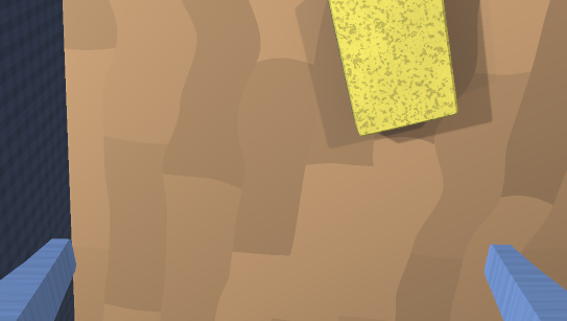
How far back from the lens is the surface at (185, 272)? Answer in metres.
0.503 metres
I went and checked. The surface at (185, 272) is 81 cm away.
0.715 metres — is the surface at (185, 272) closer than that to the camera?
no
